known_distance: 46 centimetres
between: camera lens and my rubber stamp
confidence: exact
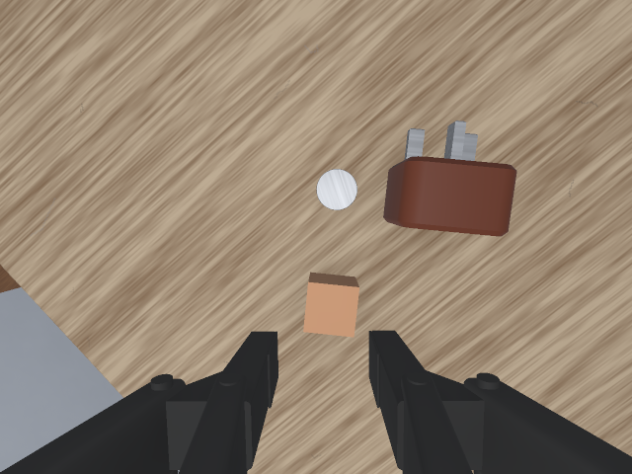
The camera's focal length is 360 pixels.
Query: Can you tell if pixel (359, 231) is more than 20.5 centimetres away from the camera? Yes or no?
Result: no
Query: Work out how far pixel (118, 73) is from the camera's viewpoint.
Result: 16.6 centimetres
